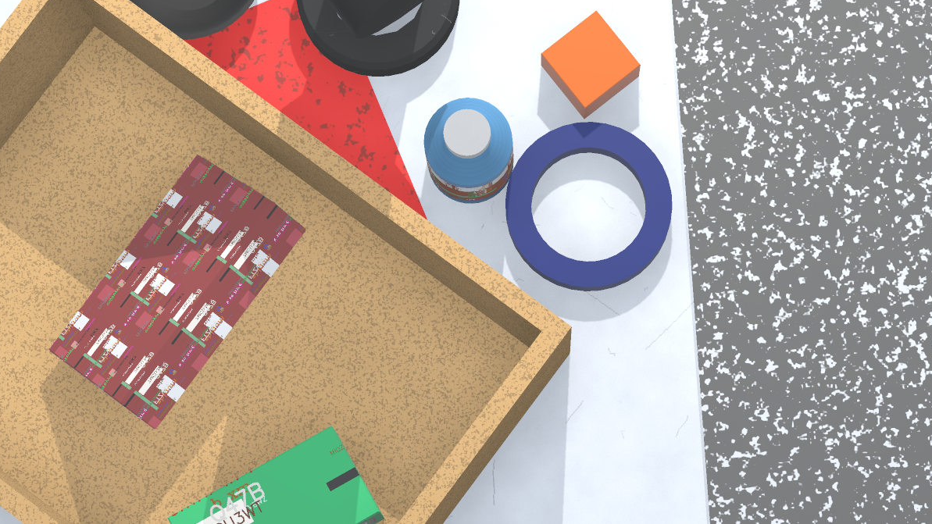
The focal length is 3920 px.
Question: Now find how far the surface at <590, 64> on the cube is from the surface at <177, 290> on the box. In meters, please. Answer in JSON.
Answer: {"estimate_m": 0.31}

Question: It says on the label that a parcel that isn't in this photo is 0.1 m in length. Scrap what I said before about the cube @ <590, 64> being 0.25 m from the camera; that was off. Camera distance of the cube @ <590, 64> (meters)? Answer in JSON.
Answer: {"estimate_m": 2.58}

